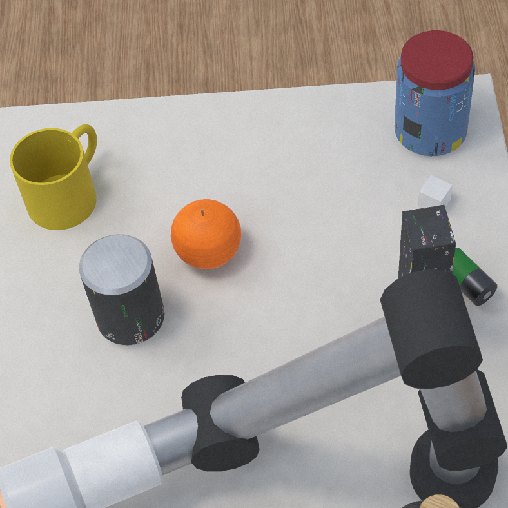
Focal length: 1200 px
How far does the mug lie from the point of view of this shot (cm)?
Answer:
139.3 cm.
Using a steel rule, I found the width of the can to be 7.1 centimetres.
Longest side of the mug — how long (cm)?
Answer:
11.5 cm.
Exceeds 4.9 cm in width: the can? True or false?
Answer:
True.
